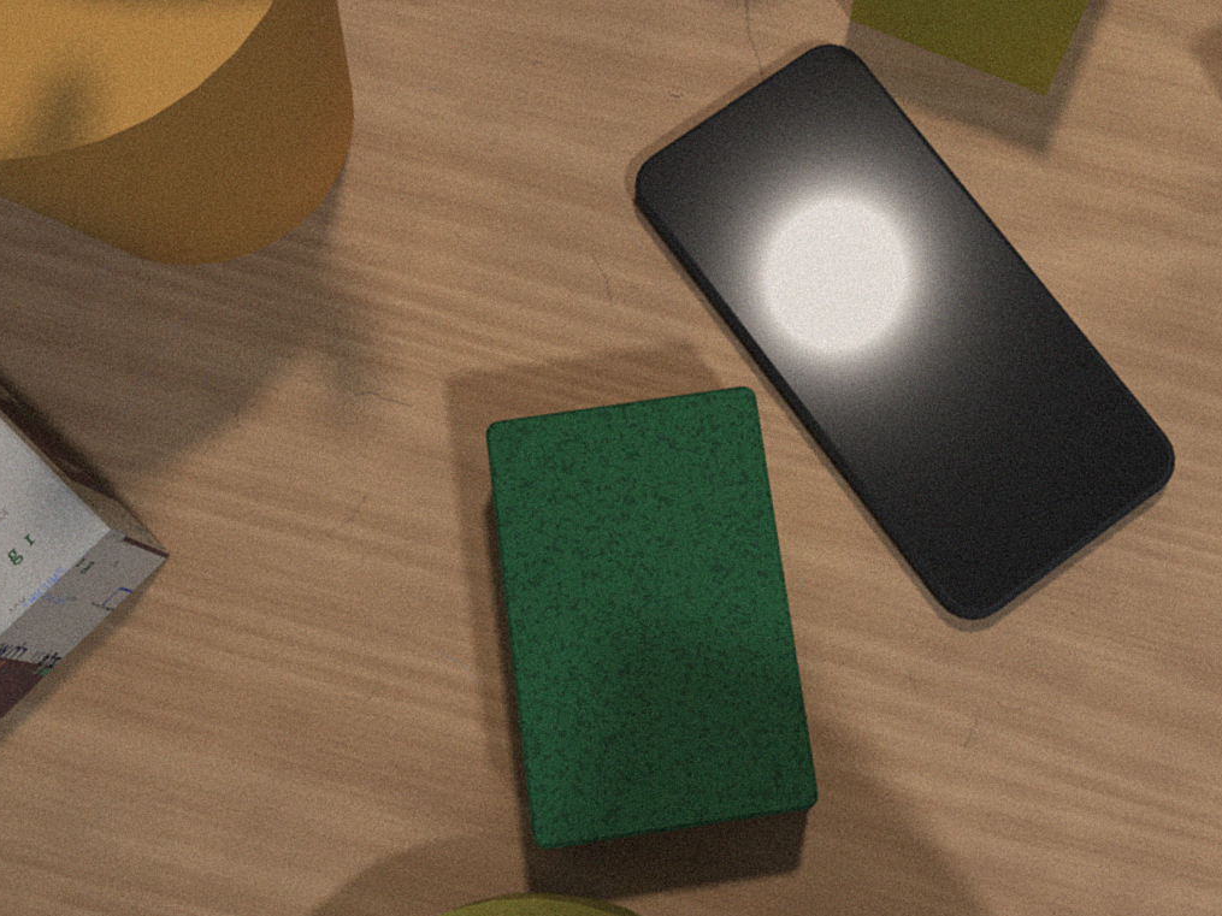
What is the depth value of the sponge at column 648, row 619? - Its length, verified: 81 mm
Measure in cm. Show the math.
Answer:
Real size = 8.1 cm (given)
Edge pixels: (613, 404), (677, 828)
Size in pixels = √((677 - 613)² + (828 - 404)²) = 429 px
Focal length ≈ 1490 px
Depth = focal length · real size / size in pixels = 1490 · 8.1 / 429 = 28.1 cm
